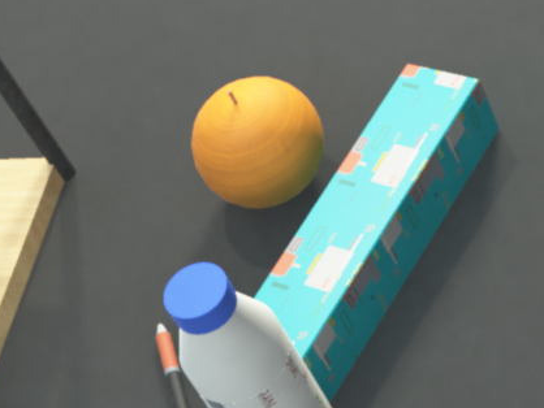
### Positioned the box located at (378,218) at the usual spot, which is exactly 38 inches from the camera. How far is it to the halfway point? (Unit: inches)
Going by the figure you gave, it's 19 inches.

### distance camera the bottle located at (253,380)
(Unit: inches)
34 inches.

